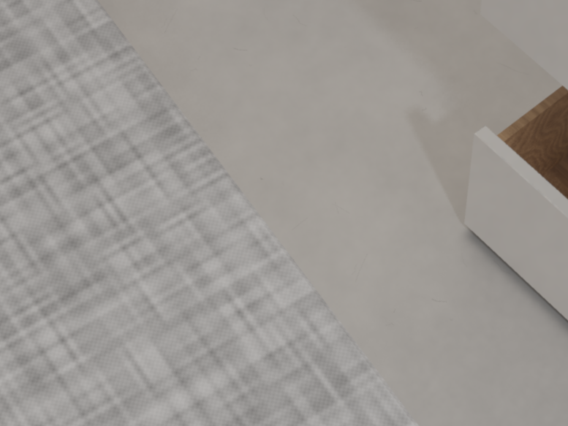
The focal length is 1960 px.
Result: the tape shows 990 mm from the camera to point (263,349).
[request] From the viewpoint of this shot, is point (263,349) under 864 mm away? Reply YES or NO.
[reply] NO.
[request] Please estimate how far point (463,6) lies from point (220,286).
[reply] Straight line: 1070 mm.
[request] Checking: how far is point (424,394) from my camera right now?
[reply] That's 1794 mm.
